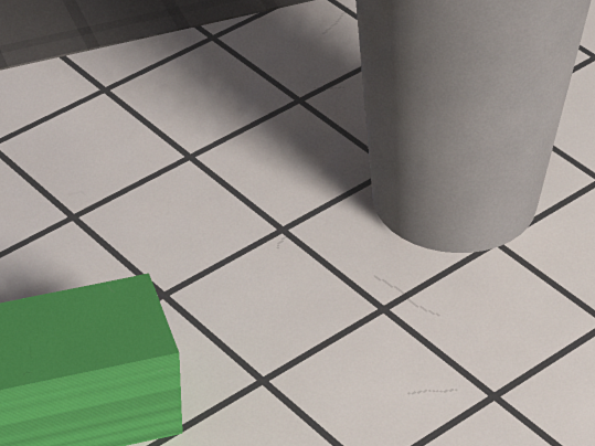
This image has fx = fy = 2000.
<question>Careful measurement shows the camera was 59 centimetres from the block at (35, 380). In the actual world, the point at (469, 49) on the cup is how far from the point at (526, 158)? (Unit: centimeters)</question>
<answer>5.8 centimetres</answer>
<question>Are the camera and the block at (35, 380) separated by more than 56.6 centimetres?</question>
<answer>Yes</answer>
